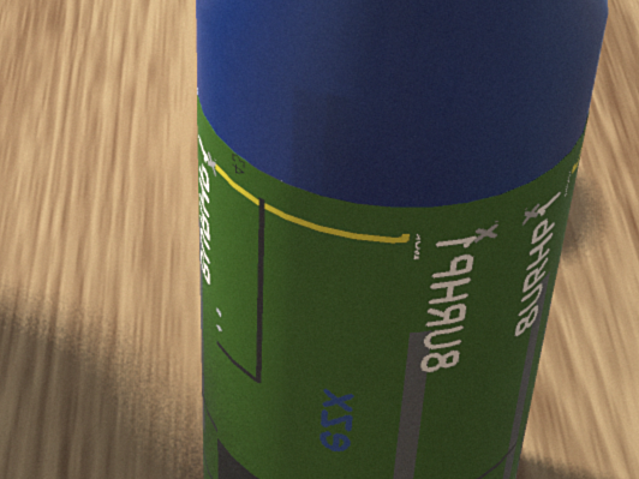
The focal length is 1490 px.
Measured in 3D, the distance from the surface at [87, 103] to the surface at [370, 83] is 21.6 centimetres.
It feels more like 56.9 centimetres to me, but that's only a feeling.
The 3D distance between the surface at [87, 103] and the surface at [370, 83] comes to 21.6 centimetres.
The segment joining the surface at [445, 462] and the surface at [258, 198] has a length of 6 centimetres.
